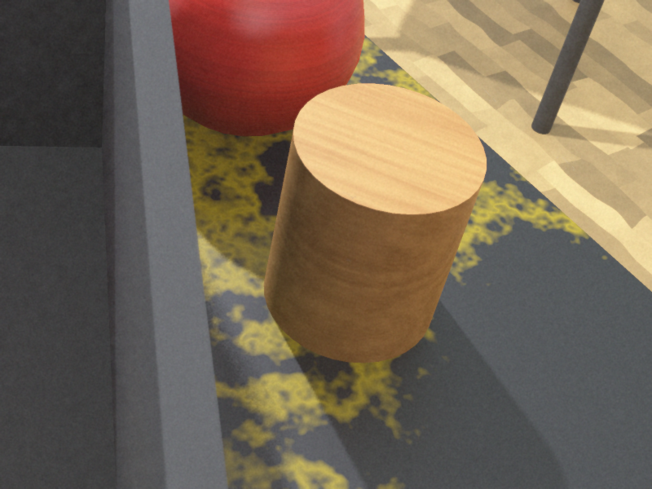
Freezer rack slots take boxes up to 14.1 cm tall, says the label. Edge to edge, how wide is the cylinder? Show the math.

Depth ≈ 28.7 cm
Endpoints: (279, 205), (459, 241)
Apparent size = √((459 − 279)² + (241 − 205)²) = 184 px
Focal length ≈ 1070 px
Actual size = depth × apparent size / focal length = 28.7 × 184 / 1070 = 4.9 cm
